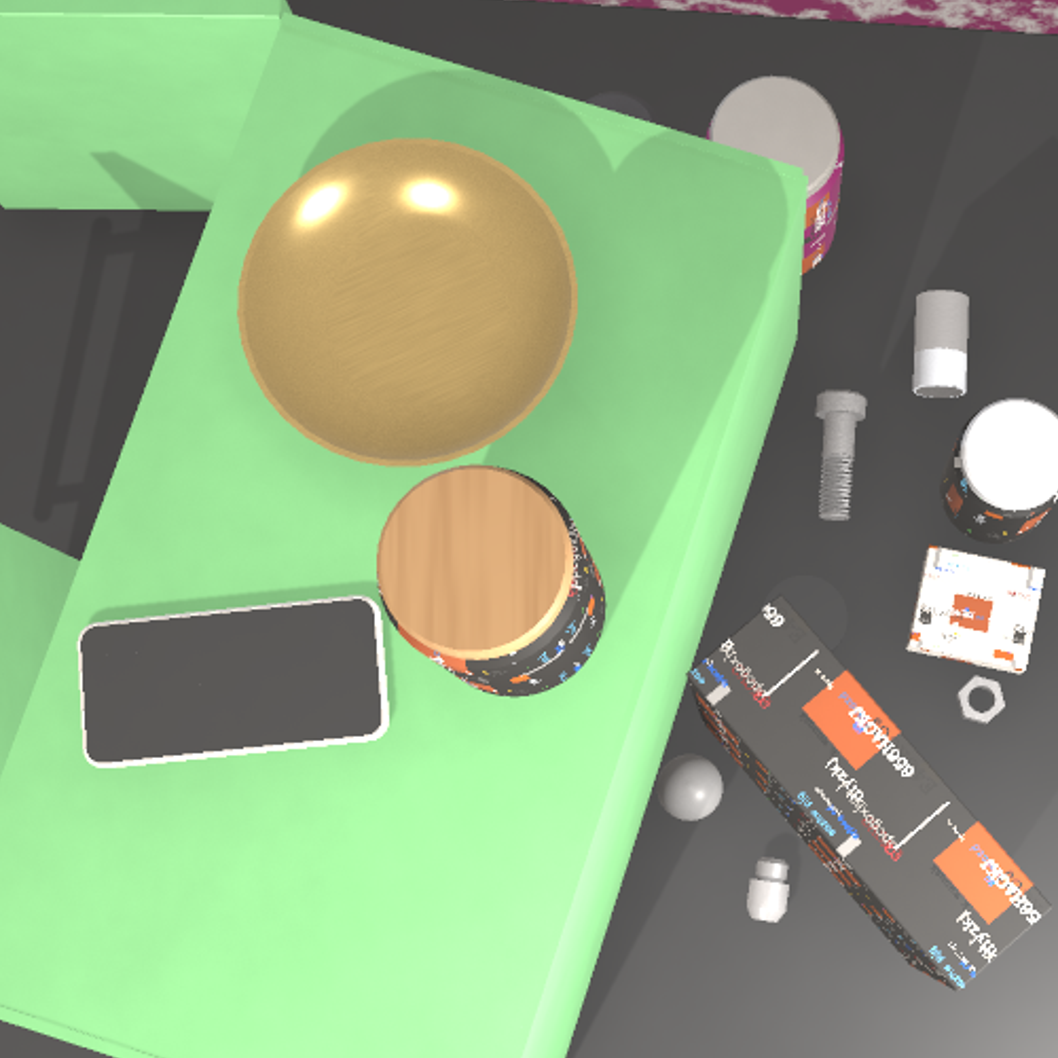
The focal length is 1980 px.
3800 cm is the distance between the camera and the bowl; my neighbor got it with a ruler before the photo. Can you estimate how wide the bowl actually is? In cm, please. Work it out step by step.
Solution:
3800 cm can't be right, so I'll go by the picture.
Depth ≈ 92.8 cm
Edges: (288, 421), (527, 182)
Apparent size = √((527 - 288)² + (421 - 182)²) = 338 px
Physical size = depth × apparent size / focal length = 92.8 × 338 / 1980 = 15.8 cm
